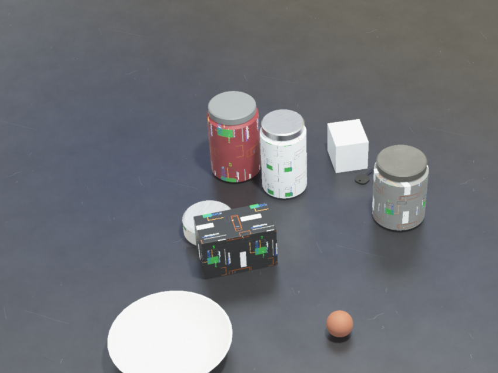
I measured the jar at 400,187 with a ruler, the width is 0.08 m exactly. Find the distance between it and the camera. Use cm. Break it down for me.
Real size ≈ 8.0 cm (given)
Endpoints: (373, 185), (426, 189)
Size in the image = √((426 − 373)² + (189 − 185)²) = 53 px
Focal length ≈ 1050 px
Distance = focal length × real size ÷ size in the image = 1050 × 8.0 ÷ 53 = 158.5 cm
